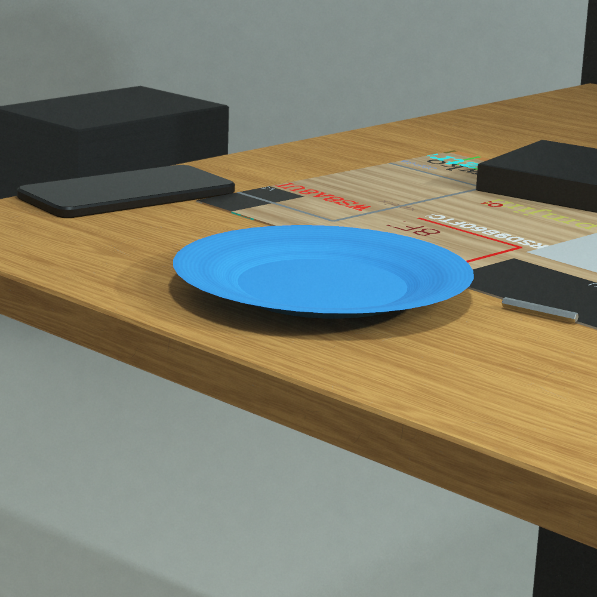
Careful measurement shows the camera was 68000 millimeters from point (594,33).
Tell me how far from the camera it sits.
About 1697 millimeters, going by the photo. Is 68000 millimeters a typo?

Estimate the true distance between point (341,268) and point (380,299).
approximately 63 millimeters

